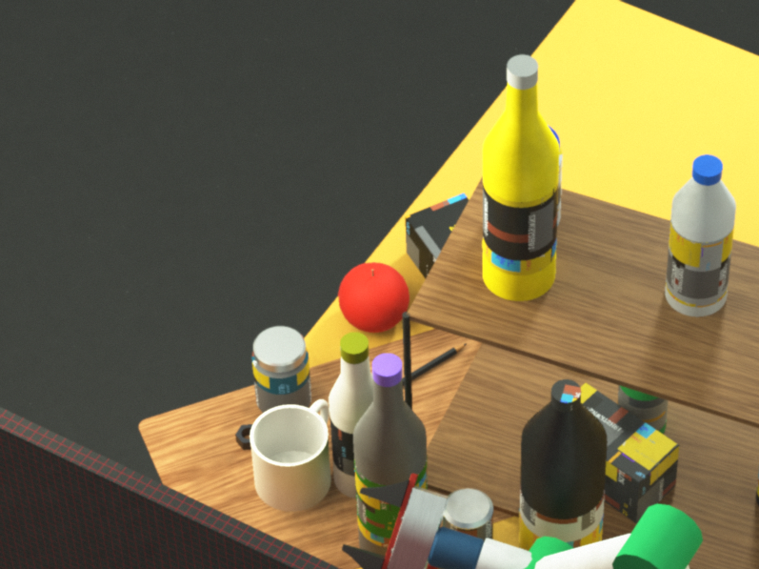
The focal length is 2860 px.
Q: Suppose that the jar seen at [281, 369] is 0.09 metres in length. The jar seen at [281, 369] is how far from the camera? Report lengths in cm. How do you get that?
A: True span ≈ 9.0 cm (as stated)
Endpoints: (277, 326), (284, 404)
Apparent span = √((284 − 277)² + (404 − 326)²) = 78 px
Distance = focal length × true span / apparent span = 2860 × 9.0 / 78 = 330.0 cm
